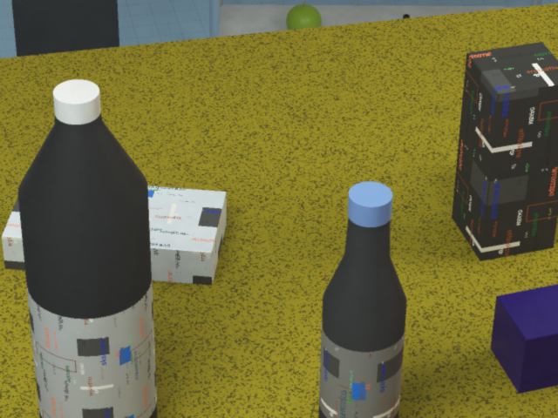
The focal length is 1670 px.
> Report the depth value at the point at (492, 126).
about 54.1 inches
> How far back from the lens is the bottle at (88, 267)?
about 43.9 inches
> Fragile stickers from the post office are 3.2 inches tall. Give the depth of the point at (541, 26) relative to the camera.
about 70.3 inches
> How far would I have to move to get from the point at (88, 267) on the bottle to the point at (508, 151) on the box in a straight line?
about 16.9 inches
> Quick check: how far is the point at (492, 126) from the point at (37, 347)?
about 16.9 inches
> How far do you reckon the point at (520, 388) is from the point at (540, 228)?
about 7.5 inches
